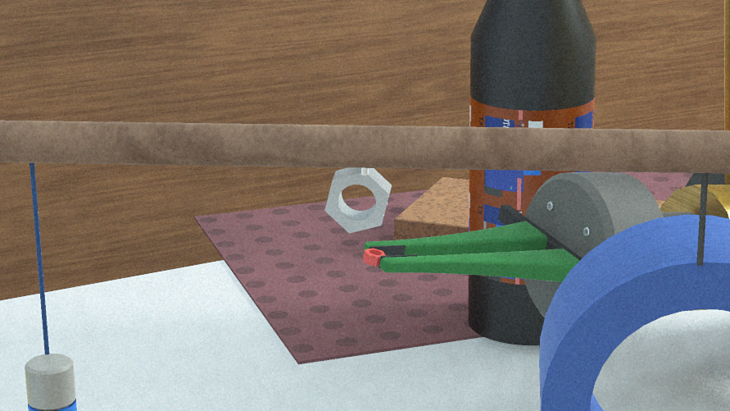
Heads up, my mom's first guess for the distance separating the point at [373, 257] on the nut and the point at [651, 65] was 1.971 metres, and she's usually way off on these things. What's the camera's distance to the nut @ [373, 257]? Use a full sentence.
The nut @ [373, 257] sits 0.776 metres from the camera.
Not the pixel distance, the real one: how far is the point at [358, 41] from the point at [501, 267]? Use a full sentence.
Taking depth into account, the point at [358, 41] and the point at [501, 267] are 0.773 metres apart.
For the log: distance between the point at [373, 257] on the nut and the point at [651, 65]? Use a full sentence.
Going straight from the point at [373, 257] on the nut to the point at [651, 65] covers 1.001 metres.
